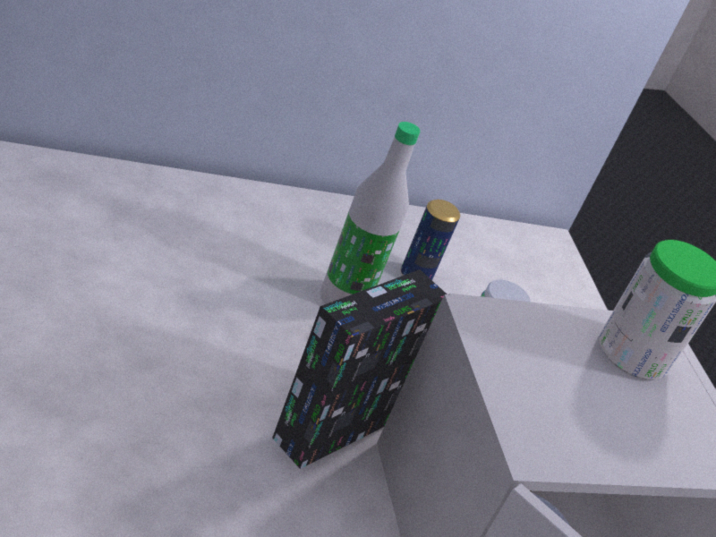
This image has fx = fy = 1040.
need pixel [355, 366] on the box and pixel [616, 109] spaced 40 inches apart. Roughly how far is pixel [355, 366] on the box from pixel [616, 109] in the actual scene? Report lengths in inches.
31.7
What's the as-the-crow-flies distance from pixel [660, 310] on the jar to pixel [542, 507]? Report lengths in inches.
10.7
